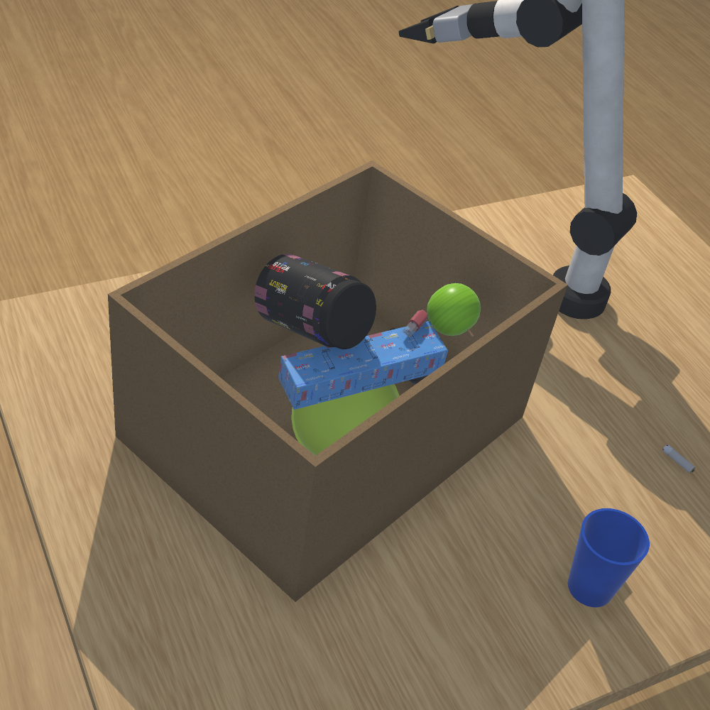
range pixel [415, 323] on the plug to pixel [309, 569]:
30.8 cm
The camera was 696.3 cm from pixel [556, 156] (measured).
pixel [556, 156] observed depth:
696.3 cm
